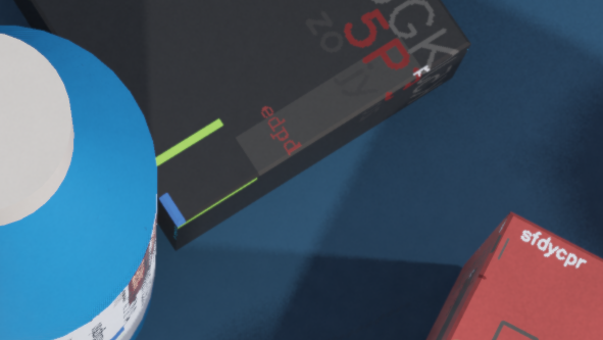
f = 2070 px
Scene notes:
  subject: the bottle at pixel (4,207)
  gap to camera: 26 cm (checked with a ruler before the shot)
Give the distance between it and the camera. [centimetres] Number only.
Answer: 26
